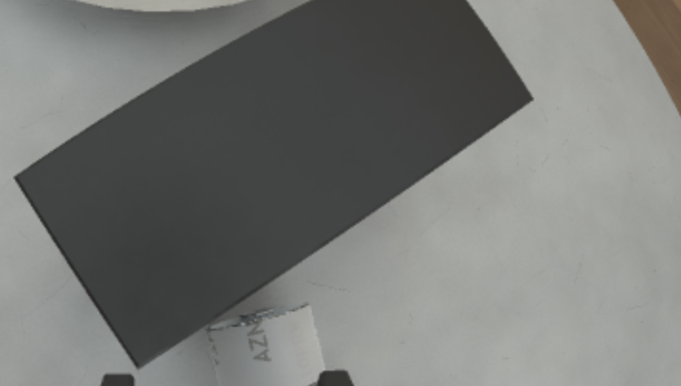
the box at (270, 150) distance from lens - 10.3 cm
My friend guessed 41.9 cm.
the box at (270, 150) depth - 10.3 cm
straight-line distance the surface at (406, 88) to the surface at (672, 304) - 21.3 cm
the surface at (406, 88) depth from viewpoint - 11.5 cm
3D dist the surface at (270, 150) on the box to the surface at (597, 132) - 19.4 cm
